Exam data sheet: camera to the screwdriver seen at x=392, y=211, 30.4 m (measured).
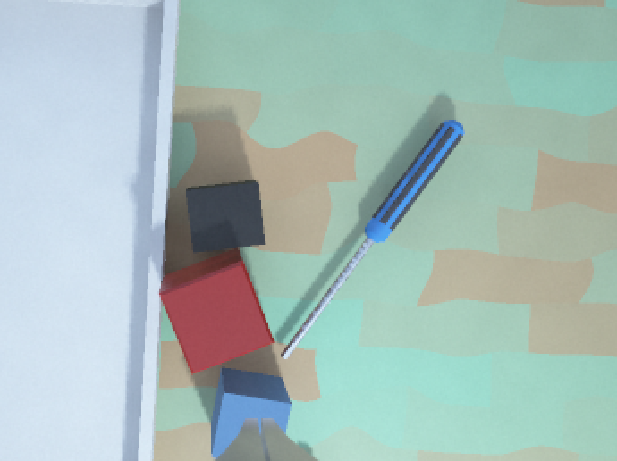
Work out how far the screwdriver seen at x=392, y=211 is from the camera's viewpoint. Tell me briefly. 30.4 m can't be right. It looks like about 30.4 centimeters.
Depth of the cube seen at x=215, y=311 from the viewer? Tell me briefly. Roughly 26.3 centimeters.
